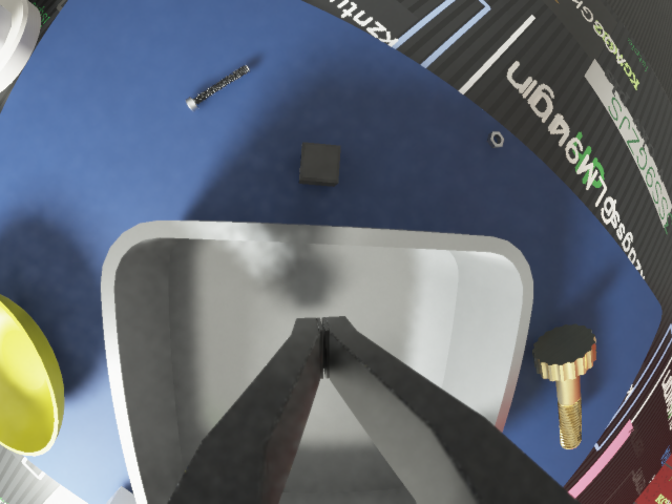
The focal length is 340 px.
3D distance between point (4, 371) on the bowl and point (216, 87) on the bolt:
27 centimeters
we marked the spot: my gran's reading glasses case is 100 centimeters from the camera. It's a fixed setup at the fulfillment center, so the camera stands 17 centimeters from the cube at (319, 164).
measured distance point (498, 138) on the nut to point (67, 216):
29 centimeters
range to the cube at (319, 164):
17 centimeters
